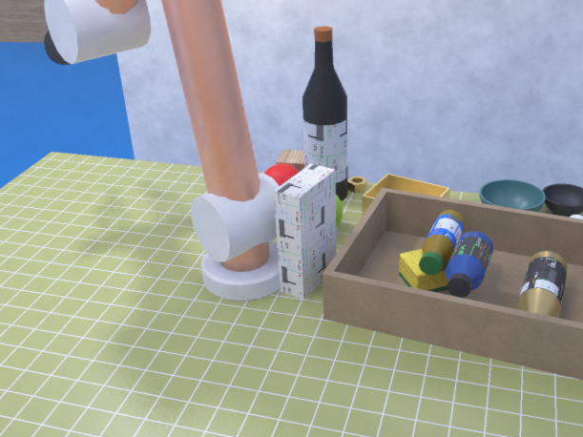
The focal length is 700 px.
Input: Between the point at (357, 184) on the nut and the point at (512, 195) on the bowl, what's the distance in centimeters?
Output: 27
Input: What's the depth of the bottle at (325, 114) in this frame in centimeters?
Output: 116.3
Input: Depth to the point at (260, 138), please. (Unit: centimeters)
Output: 172.6
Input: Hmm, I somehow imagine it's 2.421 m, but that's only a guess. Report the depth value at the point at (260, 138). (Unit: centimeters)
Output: 172.6
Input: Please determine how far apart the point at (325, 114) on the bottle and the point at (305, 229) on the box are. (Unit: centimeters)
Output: 27.9
